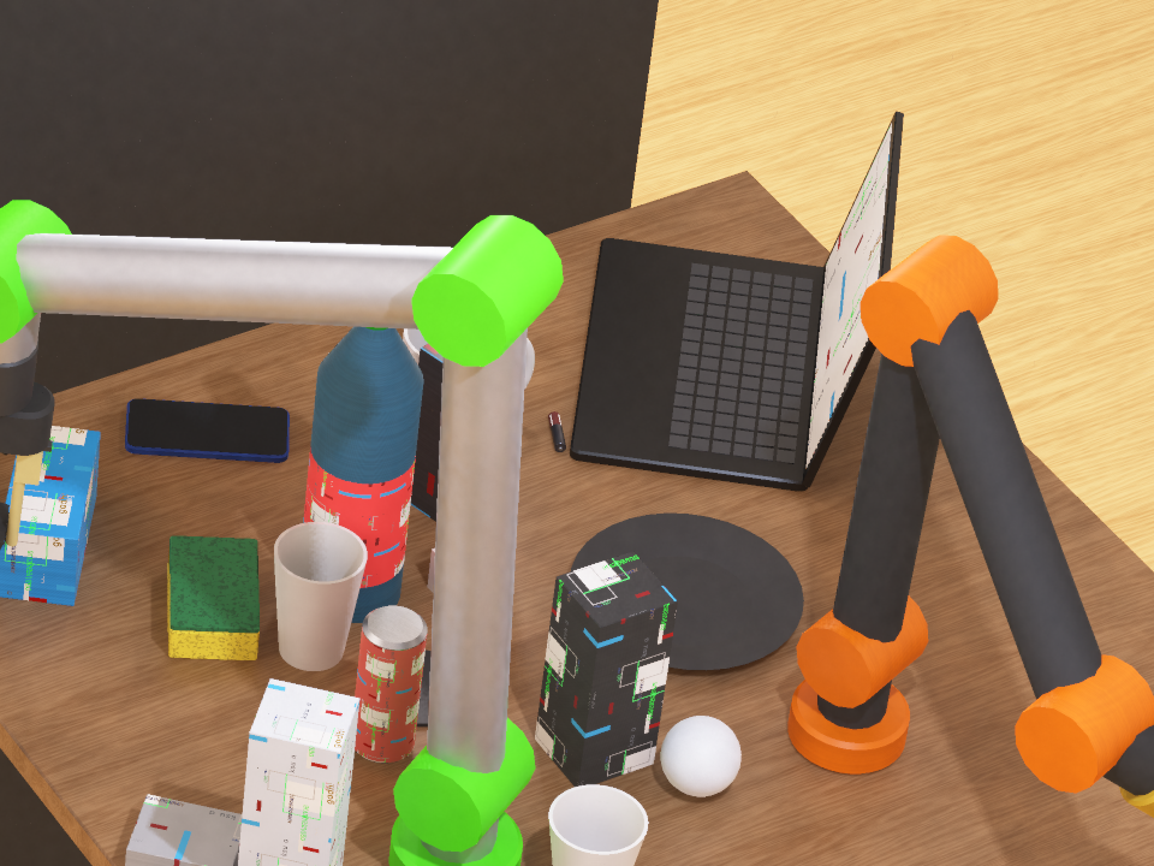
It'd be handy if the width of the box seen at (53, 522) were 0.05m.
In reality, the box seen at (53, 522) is 0.06m wide.
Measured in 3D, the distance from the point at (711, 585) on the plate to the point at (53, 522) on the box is 0.57m.
